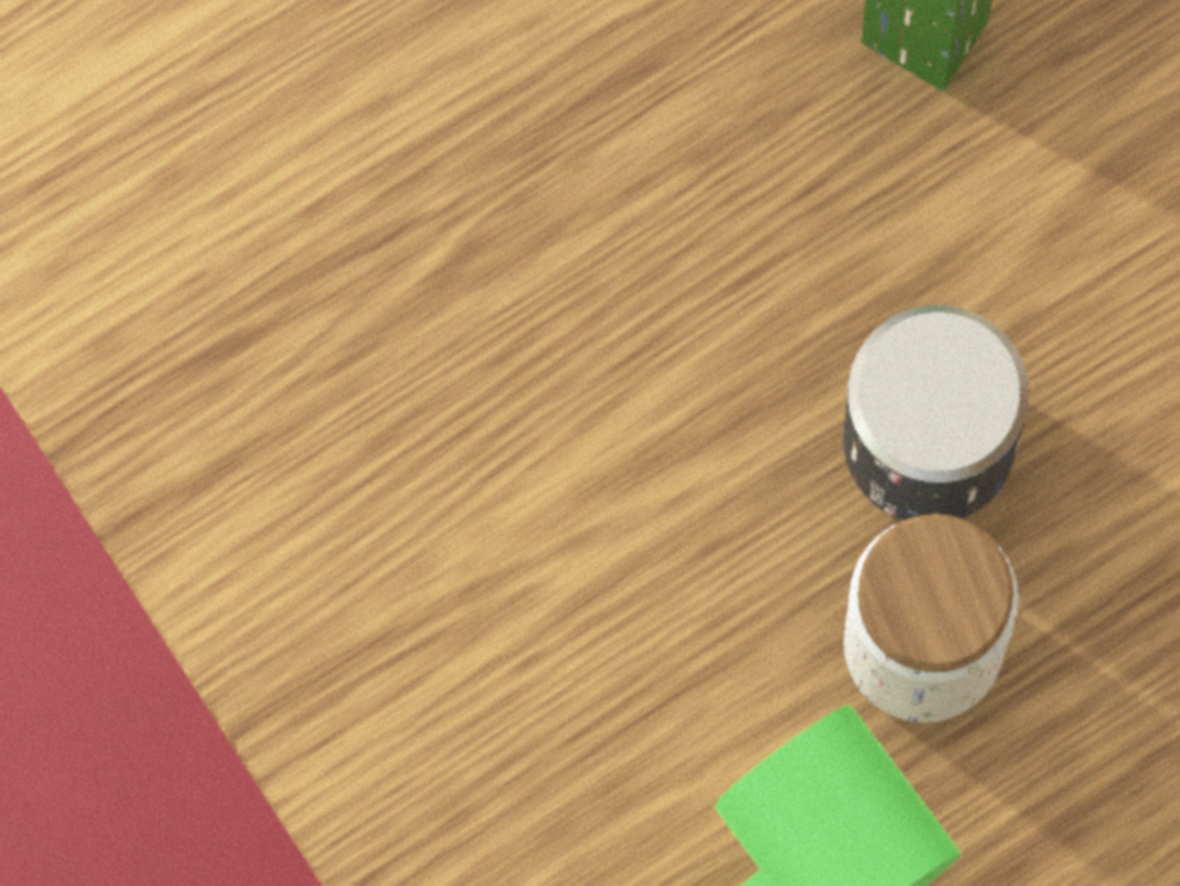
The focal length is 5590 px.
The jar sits 2.23 m from the camera.
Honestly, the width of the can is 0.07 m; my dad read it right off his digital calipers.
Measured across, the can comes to 0.07 m.
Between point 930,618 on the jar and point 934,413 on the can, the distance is 0.09 m.
